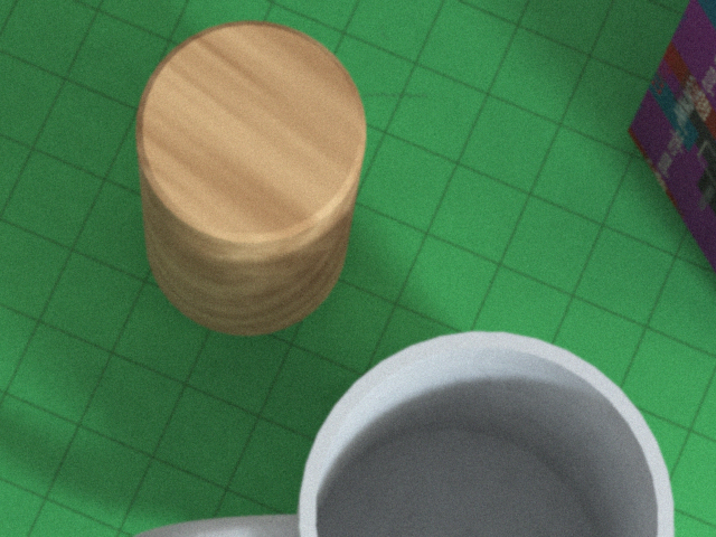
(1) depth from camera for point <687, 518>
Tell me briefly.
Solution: 0.683 meters.
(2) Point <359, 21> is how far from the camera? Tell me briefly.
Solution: Somewhere near 0.705 meters.
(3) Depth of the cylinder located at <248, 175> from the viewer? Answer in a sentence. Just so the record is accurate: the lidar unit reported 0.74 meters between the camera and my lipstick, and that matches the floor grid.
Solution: The depth is 0.603 meters.
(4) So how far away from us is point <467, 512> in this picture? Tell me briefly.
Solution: Maybe 0.677 meters.
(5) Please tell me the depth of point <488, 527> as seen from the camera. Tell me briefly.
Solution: Depth: 0.677 meters.
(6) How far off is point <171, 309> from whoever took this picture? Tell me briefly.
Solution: Depth: 0.689 meters.
